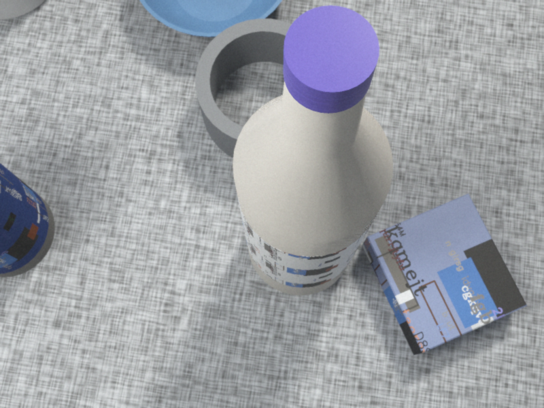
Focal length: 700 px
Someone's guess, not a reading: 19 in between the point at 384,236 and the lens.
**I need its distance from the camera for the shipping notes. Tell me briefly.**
The camera sees the point at 384,236 at a depth of 18.8 in.

